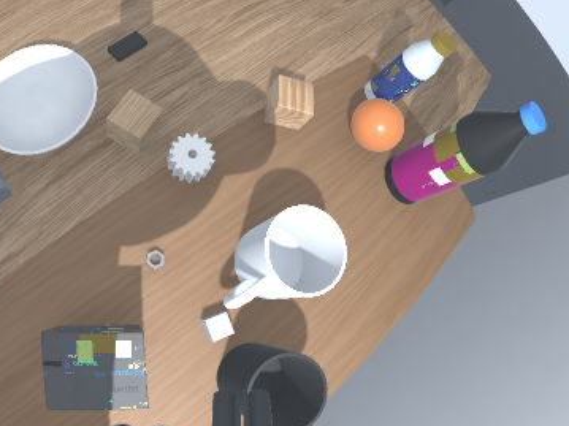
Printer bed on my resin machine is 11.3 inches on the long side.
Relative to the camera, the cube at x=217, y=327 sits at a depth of 13 inches.
